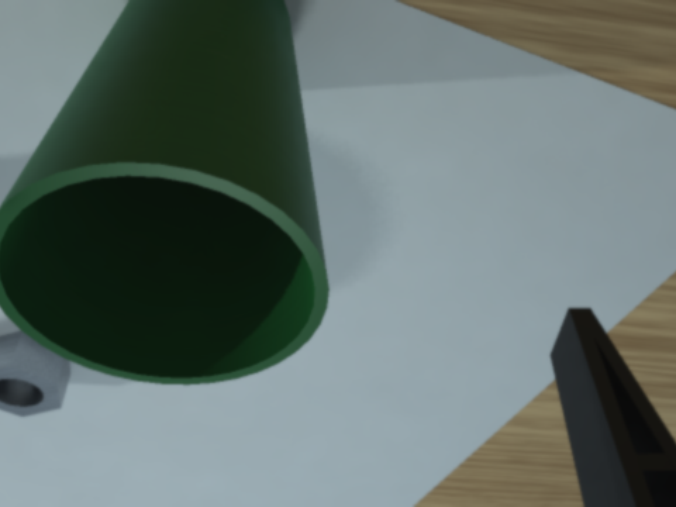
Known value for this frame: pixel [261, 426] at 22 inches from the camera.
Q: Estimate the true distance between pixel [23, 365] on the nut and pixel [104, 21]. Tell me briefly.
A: Straight line: 10 inches.
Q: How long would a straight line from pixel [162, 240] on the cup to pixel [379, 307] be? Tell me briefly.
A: 8 inches
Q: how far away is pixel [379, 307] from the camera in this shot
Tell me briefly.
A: 18 inches.
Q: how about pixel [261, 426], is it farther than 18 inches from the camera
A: yes
